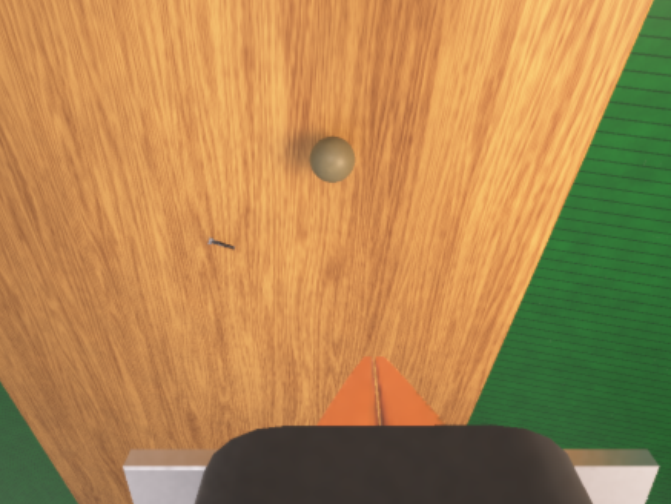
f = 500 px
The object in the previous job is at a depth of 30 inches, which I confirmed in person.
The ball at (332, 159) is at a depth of 17.6 inches.
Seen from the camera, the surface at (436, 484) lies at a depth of 3.7 inches.
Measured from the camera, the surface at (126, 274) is 25.8 inches away.
